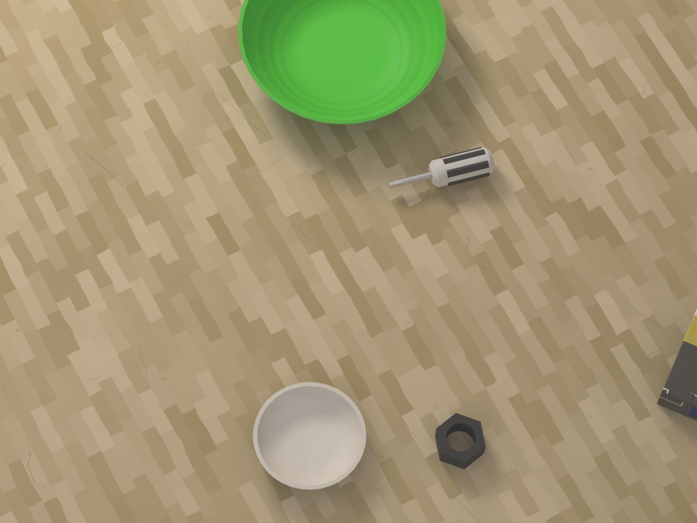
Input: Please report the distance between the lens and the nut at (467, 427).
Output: About 163 centimetres
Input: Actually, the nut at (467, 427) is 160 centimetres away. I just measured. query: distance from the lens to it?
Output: 160 centimetres
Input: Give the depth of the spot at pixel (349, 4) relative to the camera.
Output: About 174 centimetres
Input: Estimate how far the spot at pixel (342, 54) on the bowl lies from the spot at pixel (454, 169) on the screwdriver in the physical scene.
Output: About 13 centimetres
